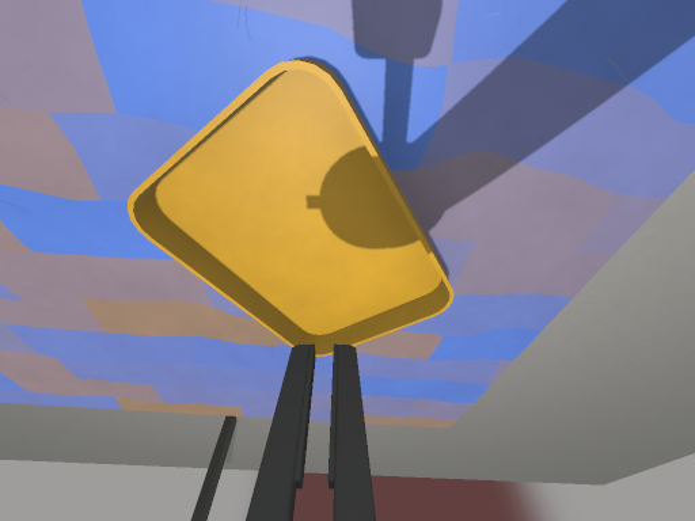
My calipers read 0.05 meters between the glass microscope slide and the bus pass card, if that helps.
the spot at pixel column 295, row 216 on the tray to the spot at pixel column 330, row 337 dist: 0.148 meters
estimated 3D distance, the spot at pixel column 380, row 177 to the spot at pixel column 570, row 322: 2.028 meters
